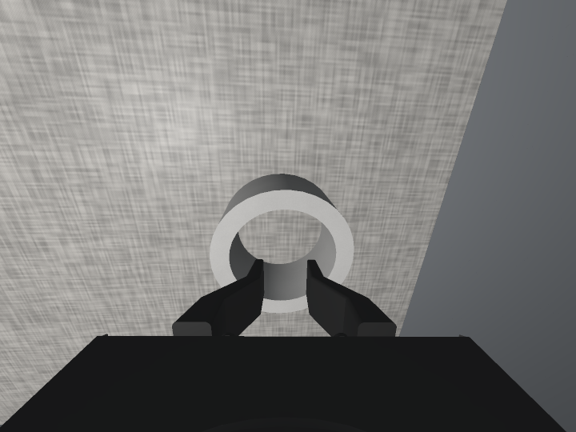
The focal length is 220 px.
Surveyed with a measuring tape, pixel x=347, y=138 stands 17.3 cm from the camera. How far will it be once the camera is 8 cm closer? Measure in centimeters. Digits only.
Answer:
9.3
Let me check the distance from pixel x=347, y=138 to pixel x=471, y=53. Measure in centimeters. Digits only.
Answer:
10.3
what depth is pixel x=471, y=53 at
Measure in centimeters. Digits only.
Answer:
15.7
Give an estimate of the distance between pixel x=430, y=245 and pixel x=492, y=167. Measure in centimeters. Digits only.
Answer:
45
